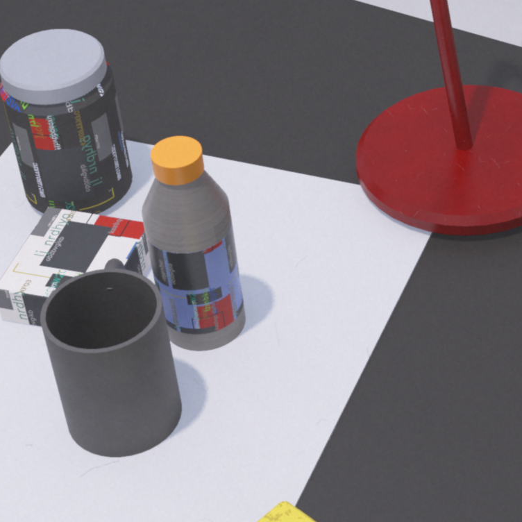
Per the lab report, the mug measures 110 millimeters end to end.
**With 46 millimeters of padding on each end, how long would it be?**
202 millimeters.

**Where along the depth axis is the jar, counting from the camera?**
1069 millimeters.

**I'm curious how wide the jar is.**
73 millimeters.

